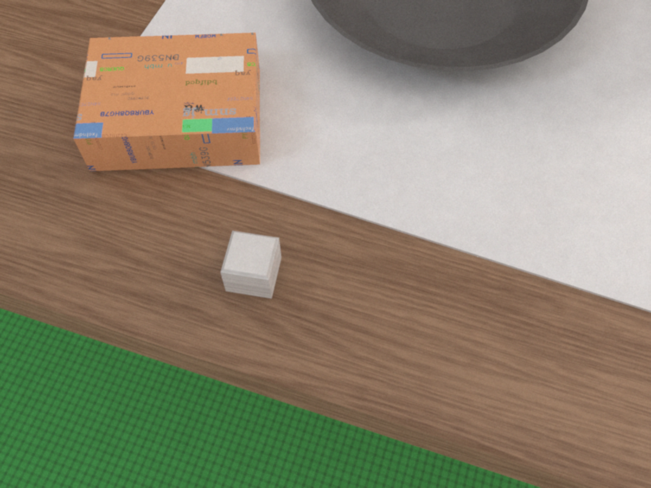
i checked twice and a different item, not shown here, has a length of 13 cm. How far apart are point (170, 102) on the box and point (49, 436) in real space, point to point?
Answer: 93 cm
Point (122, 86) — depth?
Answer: 34.1 cm
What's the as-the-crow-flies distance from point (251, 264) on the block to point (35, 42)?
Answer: 20.6 cm
